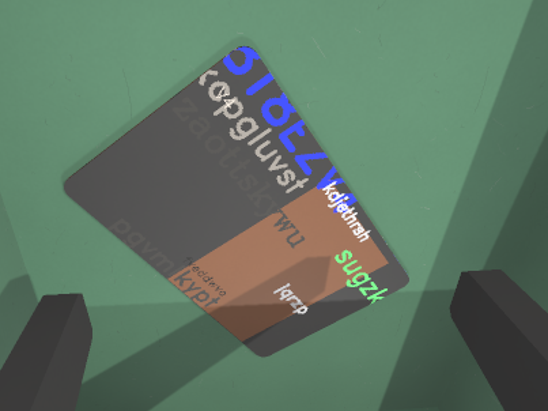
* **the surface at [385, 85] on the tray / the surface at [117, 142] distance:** 6 cm
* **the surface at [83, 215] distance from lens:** 10.3 cm
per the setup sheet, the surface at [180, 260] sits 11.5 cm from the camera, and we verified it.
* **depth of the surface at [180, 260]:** 11.5 cm
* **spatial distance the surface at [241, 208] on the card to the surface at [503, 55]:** 6.6 cm
